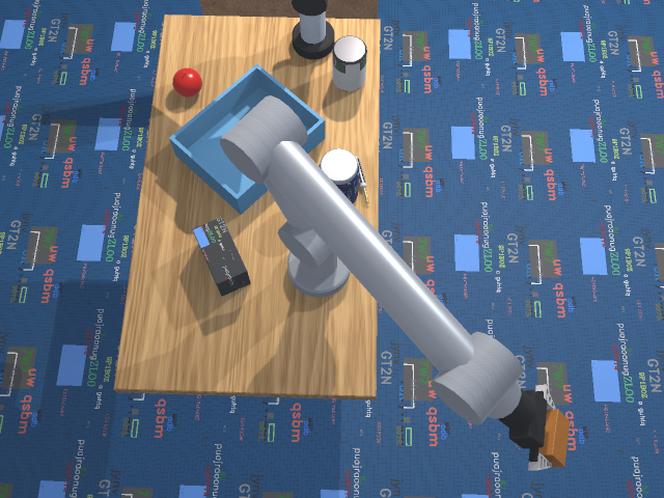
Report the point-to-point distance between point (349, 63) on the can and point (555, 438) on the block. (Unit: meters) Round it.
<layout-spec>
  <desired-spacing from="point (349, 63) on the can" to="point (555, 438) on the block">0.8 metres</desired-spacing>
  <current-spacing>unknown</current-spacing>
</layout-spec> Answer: 0.9 metres
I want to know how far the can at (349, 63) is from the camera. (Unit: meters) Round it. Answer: 1.7 metres
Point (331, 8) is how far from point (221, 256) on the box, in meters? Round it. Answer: 1.1 metres
